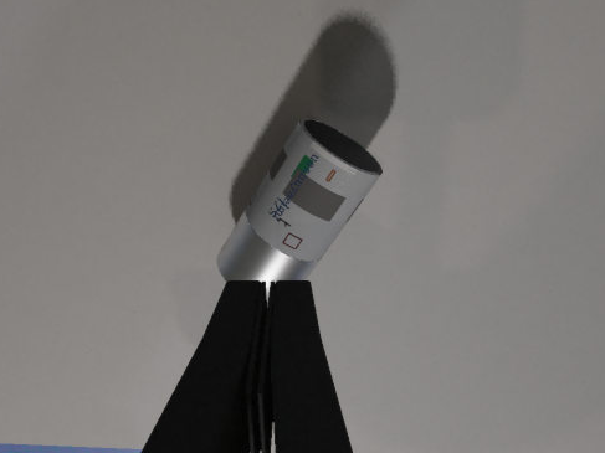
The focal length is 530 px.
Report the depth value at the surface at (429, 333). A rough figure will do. 9 inches, roughly.
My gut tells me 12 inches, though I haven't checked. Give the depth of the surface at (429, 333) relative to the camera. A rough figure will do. Approximately 9 inches.
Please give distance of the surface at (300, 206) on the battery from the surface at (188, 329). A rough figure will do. Roughly 4 inches.
